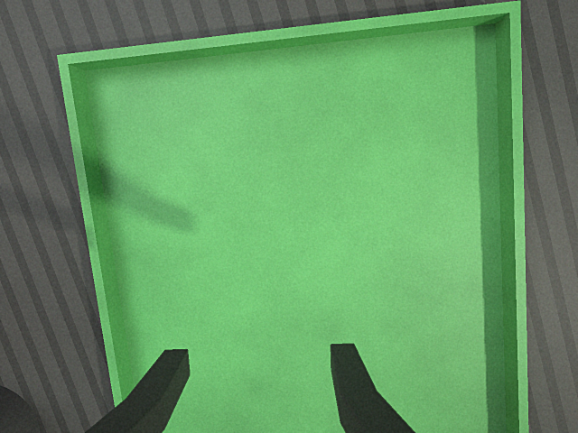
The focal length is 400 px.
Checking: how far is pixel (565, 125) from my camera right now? ~0.197 metres
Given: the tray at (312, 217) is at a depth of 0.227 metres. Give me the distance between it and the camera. 0.227 metres
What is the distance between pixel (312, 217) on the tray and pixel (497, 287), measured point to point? ~0.111 metres
